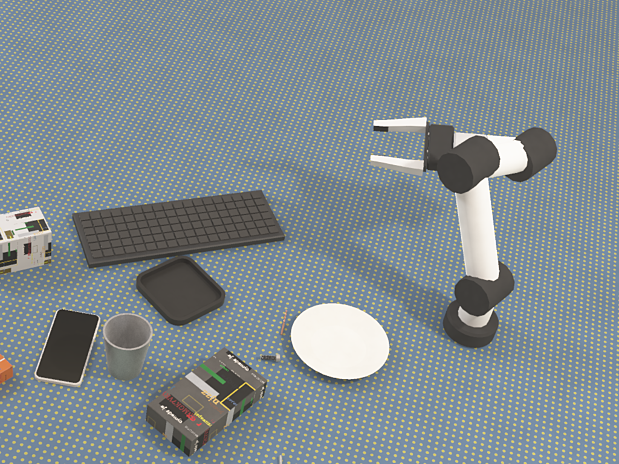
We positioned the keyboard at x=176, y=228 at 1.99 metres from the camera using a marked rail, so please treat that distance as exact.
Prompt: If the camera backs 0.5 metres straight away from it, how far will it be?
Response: 2.49 metres

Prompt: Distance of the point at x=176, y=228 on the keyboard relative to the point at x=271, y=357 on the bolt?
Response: 0.32 metres

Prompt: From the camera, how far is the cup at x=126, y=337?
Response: 1.76 metres

